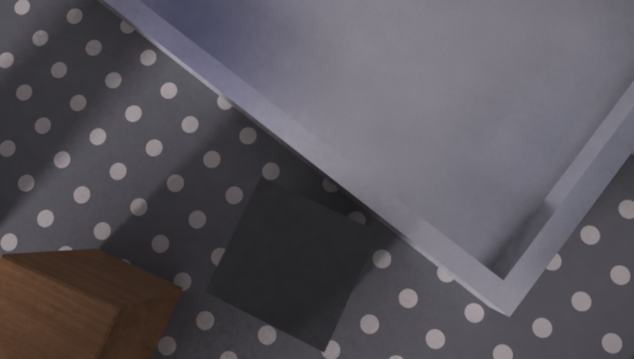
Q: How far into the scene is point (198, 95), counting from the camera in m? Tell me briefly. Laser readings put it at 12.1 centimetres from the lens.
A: 0.121 m from the camera.
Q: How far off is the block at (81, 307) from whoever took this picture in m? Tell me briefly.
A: Depth: 0.082 m.
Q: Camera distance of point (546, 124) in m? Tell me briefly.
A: 0.112 m.
